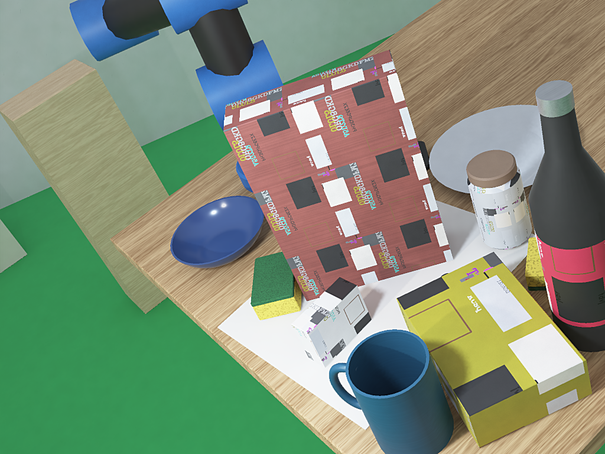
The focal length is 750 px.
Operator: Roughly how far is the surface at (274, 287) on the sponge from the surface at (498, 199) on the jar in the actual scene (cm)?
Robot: 30.6
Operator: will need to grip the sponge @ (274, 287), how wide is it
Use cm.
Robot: 6.1
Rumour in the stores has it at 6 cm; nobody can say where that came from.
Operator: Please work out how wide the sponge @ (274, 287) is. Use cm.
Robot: 6.1
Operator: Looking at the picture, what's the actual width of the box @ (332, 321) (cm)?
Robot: 9.3
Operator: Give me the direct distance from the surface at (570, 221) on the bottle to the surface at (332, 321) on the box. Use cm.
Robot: 31.1
